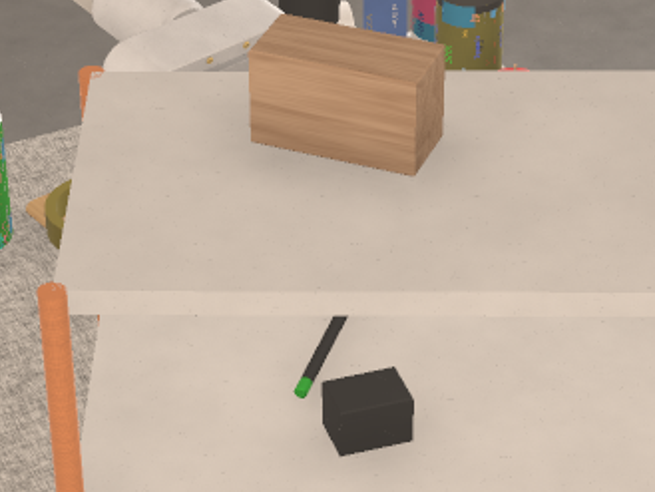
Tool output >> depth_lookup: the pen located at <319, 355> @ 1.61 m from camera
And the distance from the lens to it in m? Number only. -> 1.61
